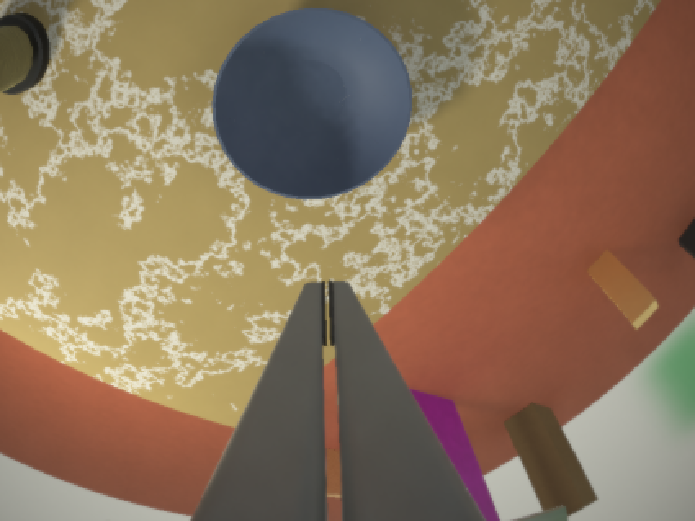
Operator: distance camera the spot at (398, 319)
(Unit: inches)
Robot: 67 inches
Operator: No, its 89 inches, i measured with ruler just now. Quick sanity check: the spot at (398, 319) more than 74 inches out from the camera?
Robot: yes
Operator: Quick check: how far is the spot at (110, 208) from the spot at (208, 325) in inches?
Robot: 12 inches
